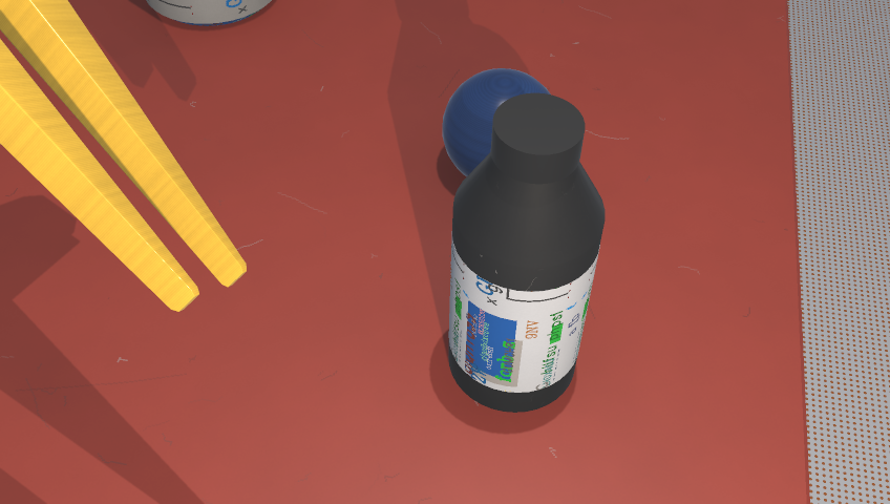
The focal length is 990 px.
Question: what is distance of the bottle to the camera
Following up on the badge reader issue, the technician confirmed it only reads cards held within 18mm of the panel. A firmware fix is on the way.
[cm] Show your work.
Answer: Real size ~ 5.2 cm
Edges: (451, 238), (596, 266)
Apparent size = sqrt((596 - 451)**2 + (266 - 238)**2) = 148 px
Depth = focal length * real size / apparent size = 990 * 5.2 / 148 = 34.8 cm
